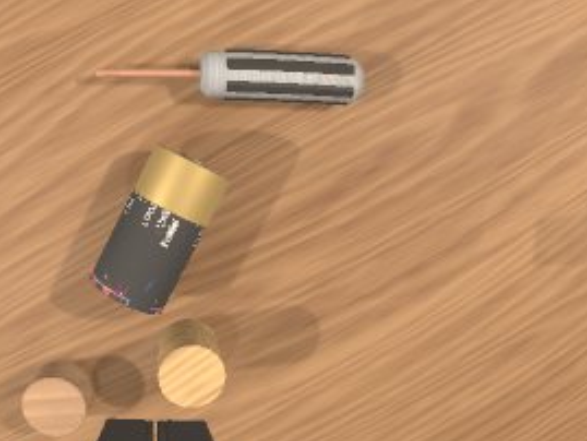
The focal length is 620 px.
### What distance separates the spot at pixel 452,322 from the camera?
About 294 millimeters from the camera.

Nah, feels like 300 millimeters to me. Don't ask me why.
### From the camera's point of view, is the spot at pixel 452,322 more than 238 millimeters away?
yes

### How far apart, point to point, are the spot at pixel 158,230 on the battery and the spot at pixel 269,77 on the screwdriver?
About 75 millimeters apart.

